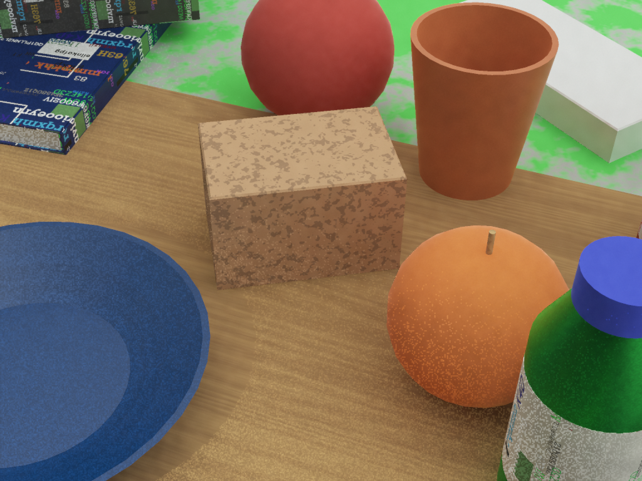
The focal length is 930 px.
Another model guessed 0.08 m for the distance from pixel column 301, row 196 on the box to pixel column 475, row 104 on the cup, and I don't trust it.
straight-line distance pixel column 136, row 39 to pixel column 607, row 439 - 0.39 m
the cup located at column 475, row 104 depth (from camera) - 0.43 m
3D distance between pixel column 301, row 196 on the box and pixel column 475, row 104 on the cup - 0.1 m
